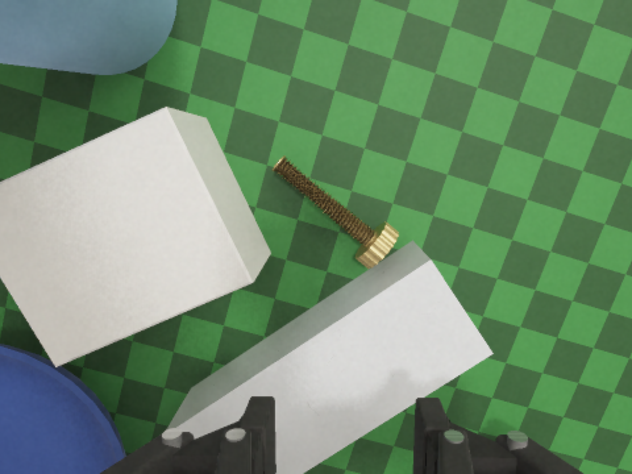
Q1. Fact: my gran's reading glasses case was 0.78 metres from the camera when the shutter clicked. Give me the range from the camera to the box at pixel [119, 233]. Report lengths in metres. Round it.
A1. 0.14 metres

